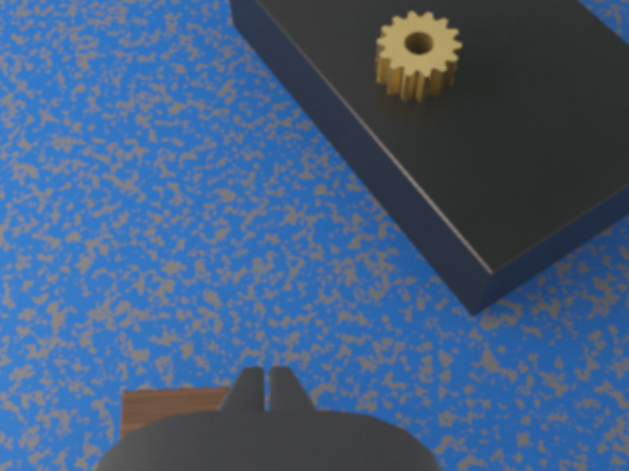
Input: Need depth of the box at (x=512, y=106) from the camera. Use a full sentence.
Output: Seen from the camera, the box at (x=512, y=106) lies at a depth of 13.6 inches.
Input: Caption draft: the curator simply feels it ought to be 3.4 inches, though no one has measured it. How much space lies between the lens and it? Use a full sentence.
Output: The z-distance from the camera to the box at (x=512, y=106) is 13.6 inches.
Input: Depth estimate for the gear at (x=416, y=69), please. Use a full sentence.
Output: In camera coordinates, the gear at (x=416, y=69) has a depth of 13.1 inches.
